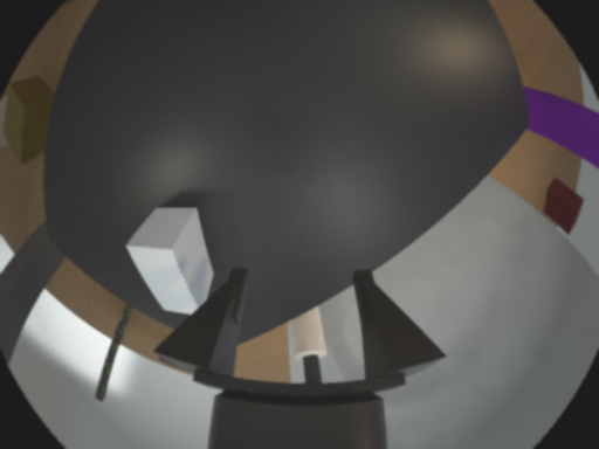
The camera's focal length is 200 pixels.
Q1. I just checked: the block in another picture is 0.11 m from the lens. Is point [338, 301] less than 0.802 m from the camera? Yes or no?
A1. yes

